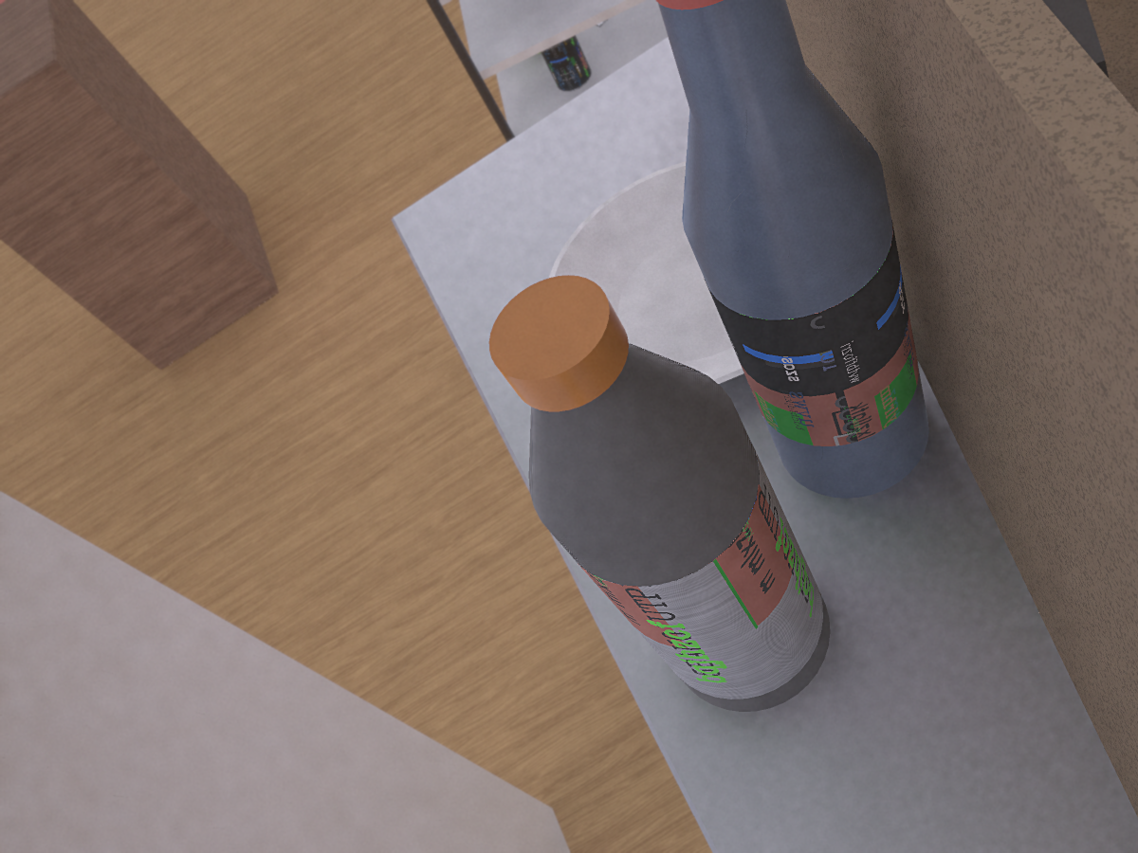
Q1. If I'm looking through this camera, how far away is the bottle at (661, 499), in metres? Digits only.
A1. 0.24

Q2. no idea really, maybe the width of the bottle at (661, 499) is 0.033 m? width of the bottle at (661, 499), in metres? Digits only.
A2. 0.058

